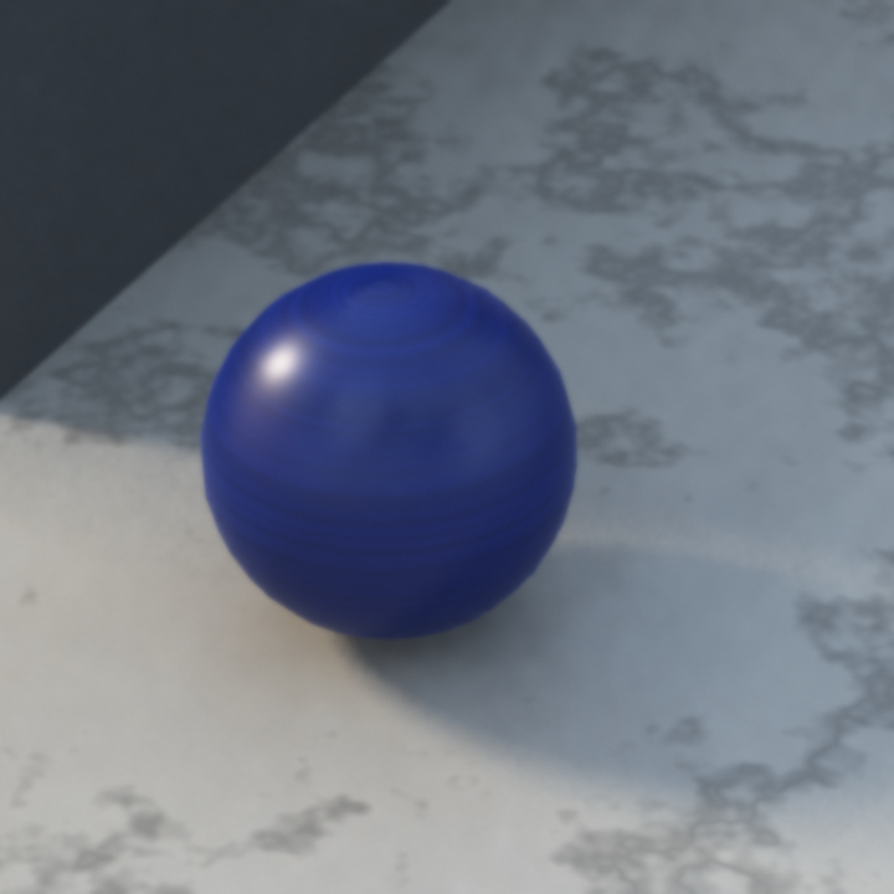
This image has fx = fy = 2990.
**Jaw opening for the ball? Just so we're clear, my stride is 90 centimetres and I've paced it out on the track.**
Around 4.2 centimetres, I'd say.

